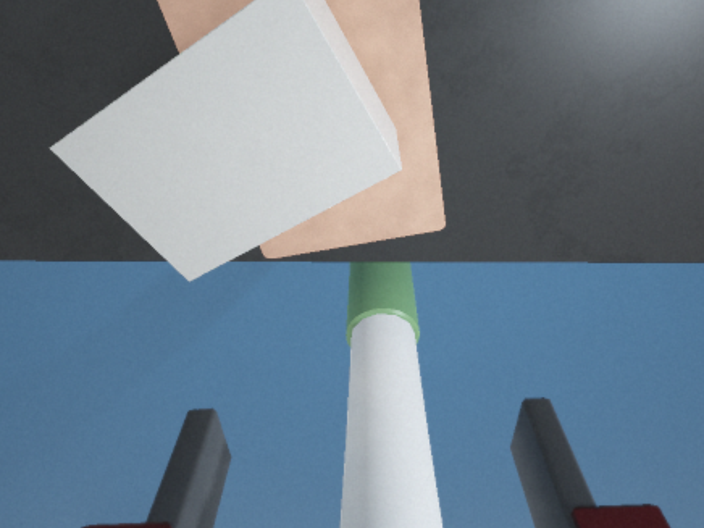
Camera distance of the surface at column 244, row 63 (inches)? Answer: 11.6
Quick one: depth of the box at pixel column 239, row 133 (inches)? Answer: 12.7
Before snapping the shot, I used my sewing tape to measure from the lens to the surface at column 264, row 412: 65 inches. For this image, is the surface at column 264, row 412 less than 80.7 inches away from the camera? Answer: Yes.
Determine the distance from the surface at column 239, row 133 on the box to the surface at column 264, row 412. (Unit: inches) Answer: 58.8
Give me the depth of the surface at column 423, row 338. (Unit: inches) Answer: 55.3
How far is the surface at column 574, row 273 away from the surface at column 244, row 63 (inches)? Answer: 46.9
